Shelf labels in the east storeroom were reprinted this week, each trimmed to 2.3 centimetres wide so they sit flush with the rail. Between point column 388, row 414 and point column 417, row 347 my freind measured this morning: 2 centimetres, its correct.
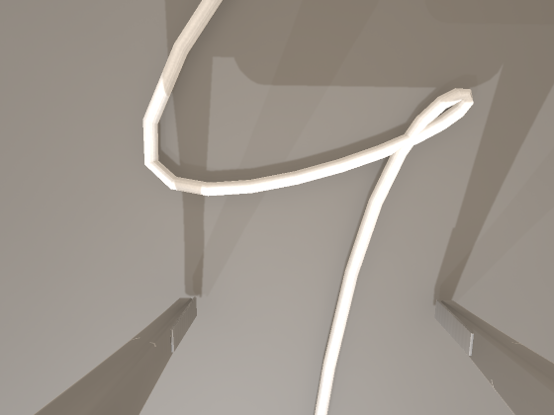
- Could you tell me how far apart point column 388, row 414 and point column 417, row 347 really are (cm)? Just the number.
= 2
